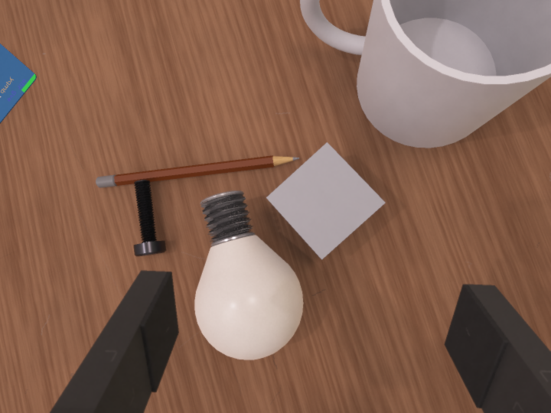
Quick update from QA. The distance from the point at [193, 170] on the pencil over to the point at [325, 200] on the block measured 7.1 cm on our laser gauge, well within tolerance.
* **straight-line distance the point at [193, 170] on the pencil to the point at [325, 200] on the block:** 7.1 cm
